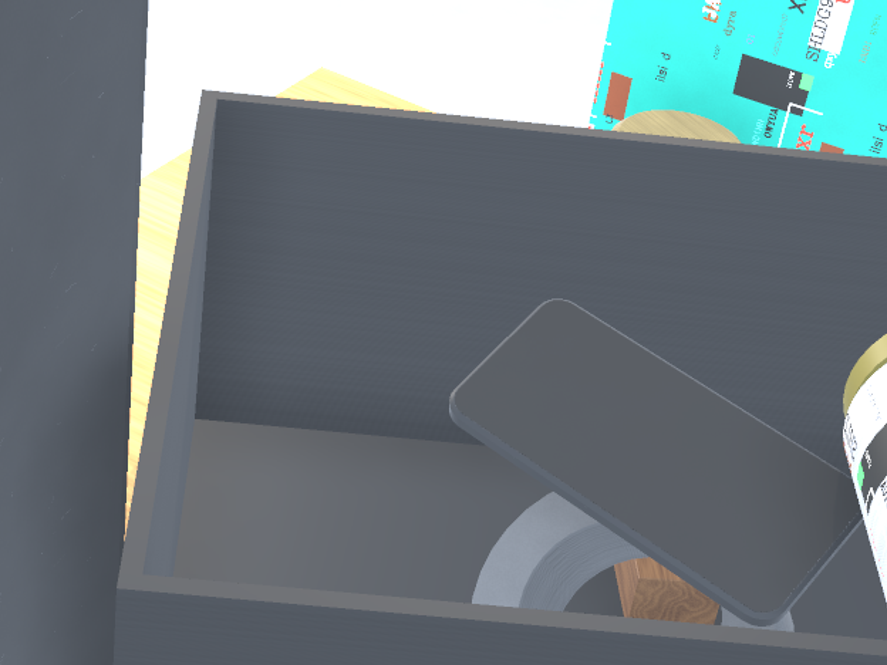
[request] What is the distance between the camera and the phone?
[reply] Approximately 701 millimetres
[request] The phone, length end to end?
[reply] Approximately 147 millimetres
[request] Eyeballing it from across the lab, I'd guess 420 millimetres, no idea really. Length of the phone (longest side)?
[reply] Approximately 147 millimetres
